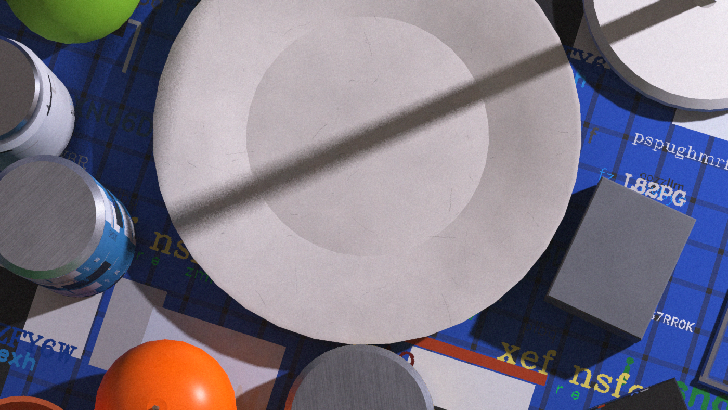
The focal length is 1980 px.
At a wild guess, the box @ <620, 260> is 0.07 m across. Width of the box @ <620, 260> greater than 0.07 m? No
